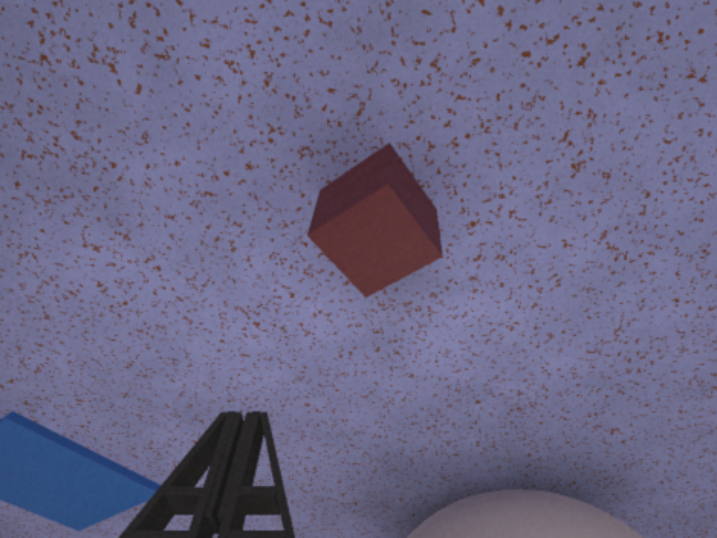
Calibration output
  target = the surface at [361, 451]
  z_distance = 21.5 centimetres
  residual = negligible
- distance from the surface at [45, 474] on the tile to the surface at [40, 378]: 7.7 centimetres.
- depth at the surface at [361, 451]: 21.5 centimetres.
